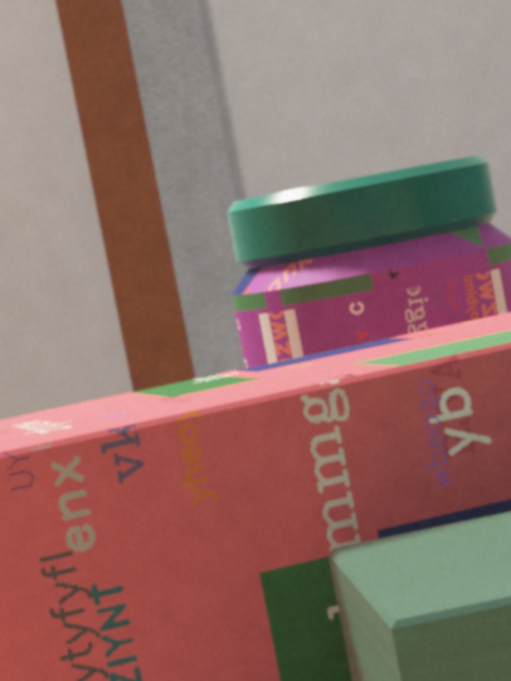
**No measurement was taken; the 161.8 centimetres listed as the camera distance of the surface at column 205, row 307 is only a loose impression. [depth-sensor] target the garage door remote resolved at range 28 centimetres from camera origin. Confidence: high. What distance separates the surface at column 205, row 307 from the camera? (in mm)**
2698

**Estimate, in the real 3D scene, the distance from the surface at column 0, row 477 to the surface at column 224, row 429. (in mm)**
33

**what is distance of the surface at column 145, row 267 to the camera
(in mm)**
2671

